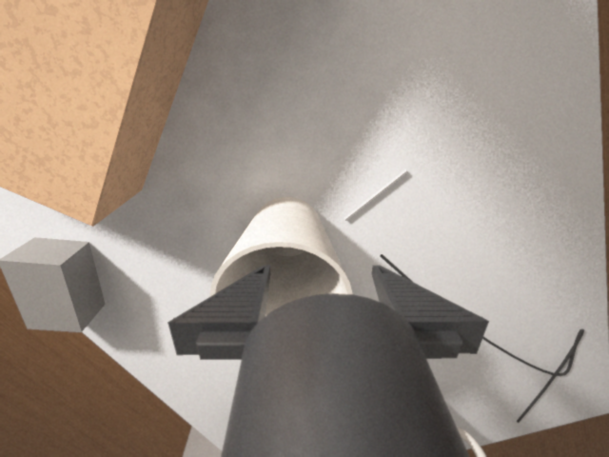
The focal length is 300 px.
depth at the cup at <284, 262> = 26.9 centimeters
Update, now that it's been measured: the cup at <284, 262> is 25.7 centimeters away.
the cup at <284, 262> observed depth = 25.7 centimeters
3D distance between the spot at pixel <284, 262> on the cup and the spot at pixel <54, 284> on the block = 18.1 centimeters
